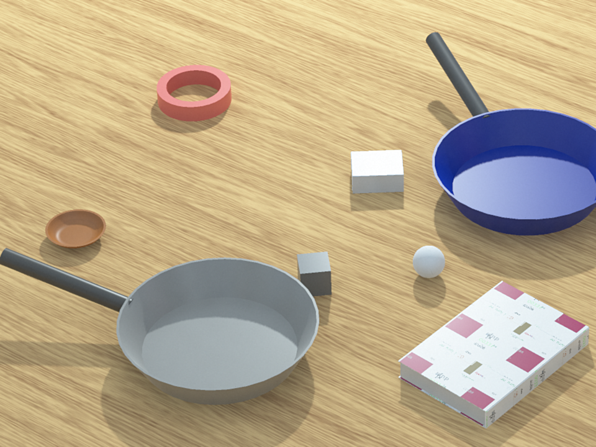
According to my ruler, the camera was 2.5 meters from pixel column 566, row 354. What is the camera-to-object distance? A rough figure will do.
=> Depth: 2.5 meters.
